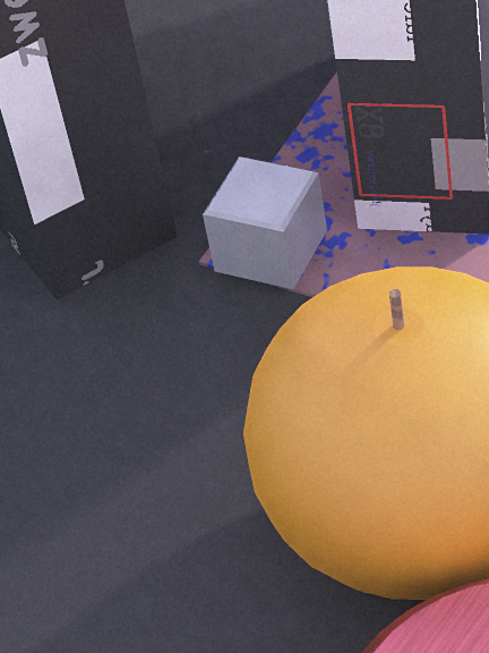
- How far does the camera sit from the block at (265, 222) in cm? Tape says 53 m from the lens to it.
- 53 m can't be right. It looks like about 52.6 cm.
